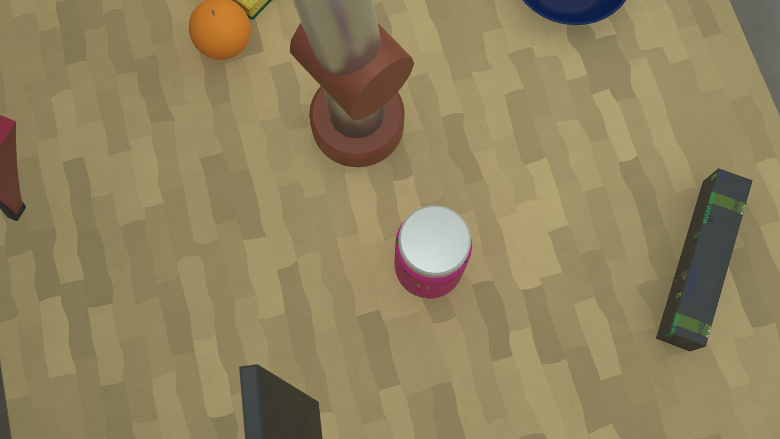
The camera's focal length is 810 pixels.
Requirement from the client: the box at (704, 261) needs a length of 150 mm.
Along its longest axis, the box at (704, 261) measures 184 mm.
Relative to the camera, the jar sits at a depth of 724 mm.
